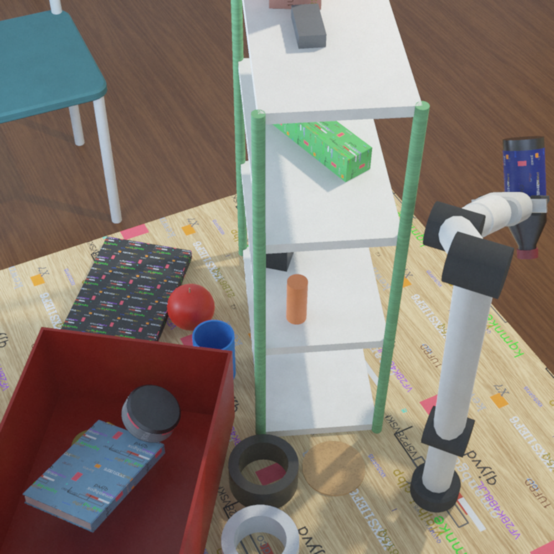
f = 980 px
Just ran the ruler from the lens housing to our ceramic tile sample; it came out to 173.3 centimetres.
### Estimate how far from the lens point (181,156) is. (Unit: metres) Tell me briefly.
The depth of point (181,156) is 3 metres.

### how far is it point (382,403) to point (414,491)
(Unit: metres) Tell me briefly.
Measured point to point, point (382,403) and point (414,491) are 0.14 metres apart.

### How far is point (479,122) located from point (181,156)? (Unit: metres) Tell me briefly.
Point (479,122) and point (181,156) are 0.95 metres apart.

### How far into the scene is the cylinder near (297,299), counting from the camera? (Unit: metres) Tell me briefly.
The distance from the camera to the cylinder near (297,299) is 1.41 metres.

